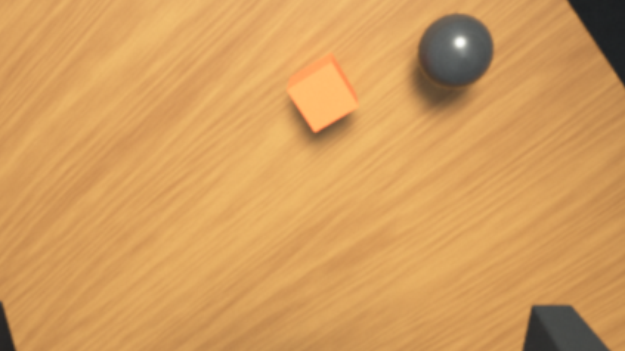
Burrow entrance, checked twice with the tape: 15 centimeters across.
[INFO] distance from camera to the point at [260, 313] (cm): 52.2
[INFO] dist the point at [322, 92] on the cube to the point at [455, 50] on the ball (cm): 10.1
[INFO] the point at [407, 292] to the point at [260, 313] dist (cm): 15.3
